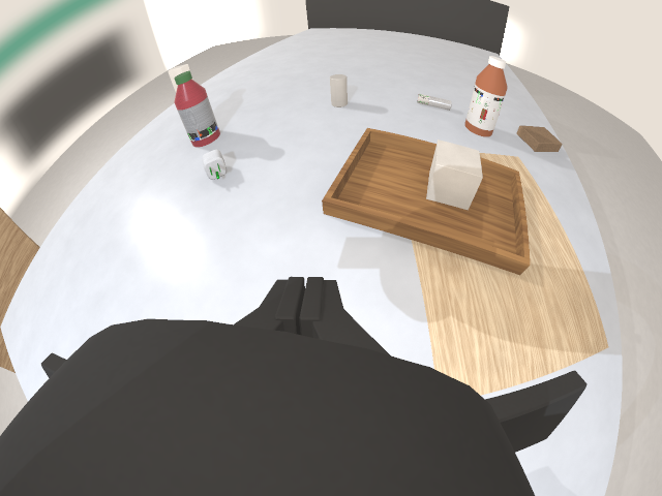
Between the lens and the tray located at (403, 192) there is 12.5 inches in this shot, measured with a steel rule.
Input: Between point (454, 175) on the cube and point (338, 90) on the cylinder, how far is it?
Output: 11.8 inches
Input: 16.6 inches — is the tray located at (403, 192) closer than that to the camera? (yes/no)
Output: Yes
